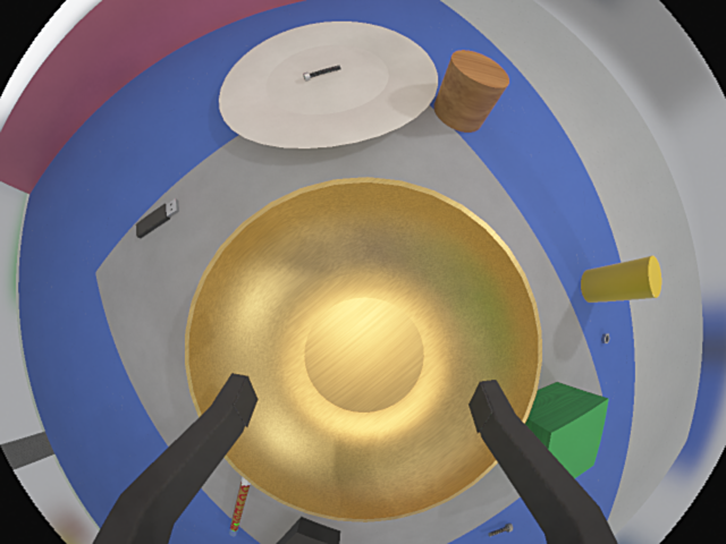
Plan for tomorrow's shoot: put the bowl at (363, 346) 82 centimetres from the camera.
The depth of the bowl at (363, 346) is 15.5 centimetres.
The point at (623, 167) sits 116.5 centimetres from the camera.
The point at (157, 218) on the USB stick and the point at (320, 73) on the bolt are 19.6 centimetres apart.
